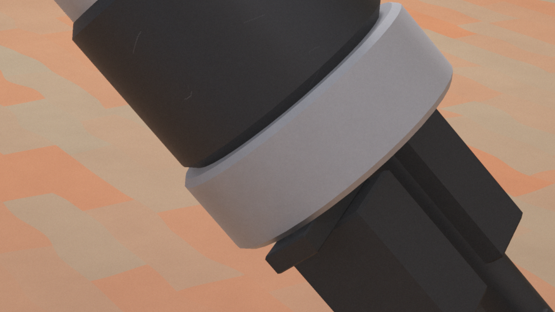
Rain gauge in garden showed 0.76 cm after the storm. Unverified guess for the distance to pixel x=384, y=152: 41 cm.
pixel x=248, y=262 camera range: 86 cm
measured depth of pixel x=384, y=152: 32 cm
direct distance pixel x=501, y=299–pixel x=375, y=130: 8 cm
